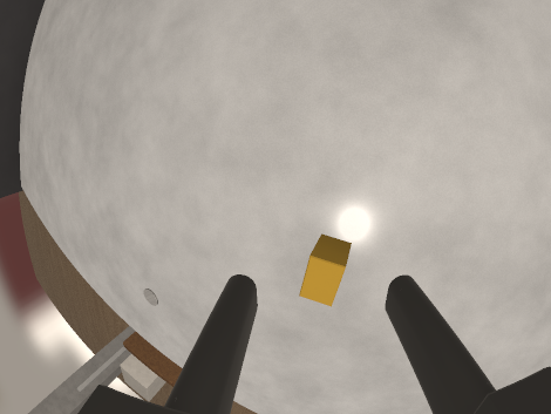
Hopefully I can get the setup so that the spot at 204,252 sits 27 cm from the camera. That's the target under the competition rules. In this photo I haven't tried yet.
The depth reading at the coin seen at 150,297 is 24 cm.
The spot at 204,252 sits 19 cm from the camera.
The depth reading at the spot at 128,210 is 21 cm.
